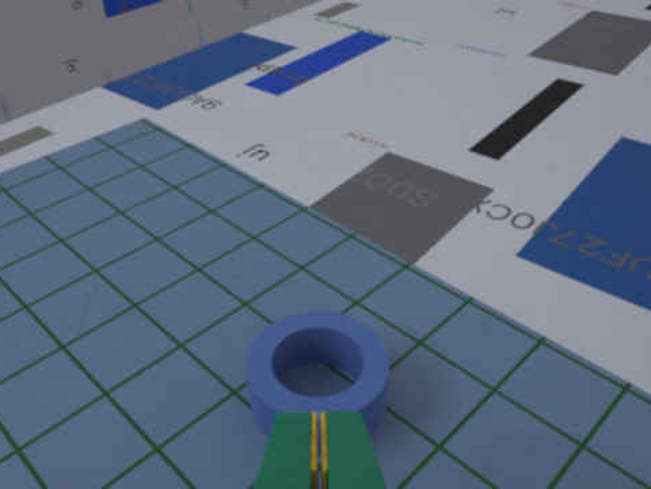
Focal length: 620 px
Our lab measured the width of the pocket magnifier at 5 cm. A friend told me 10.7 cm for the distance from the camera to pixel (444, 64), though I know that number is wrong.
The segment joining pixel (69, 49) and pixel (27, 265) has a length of 39 cm.
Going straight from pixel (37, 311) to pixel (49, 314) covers 0.6 cm.
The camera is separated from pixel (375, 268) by 28.5 cm.
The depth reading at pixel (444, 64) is 48 cm.
